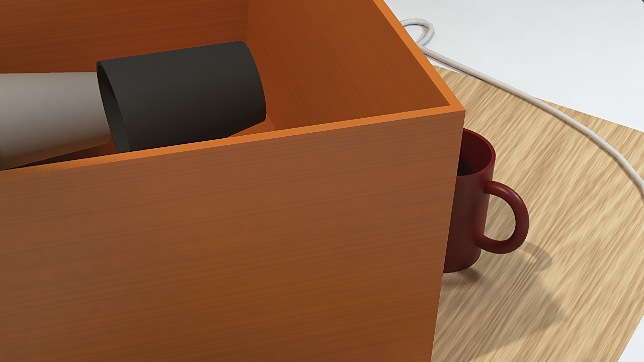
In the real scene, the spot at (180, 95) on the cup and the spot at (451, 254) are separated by 23.4 centimeters, point to point.
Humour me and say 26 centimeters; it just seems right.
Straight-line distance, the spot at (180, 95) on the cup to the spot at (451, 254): 23.4 centimeters.
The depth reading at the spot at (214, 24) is 136.9 centimeters.
